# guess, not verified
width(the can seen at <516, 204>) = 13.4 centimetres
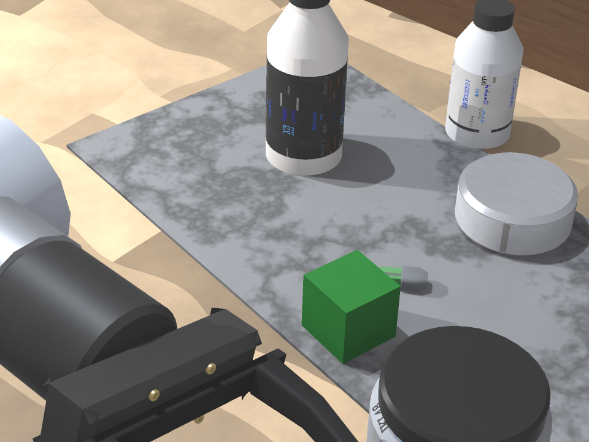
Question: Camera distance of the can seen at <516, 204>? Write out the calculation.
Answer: Physical size ≈ 8.3 cm
Edges: (457, 194), (574, 213)
Size in the image = √((574 - 457)² + (213 - 194)²) = 119 px
Focal length ≈ 1260 px
Distance = focal length · physical size / size in the image = 1260 · 8.3 / 119 = 87.9 cm
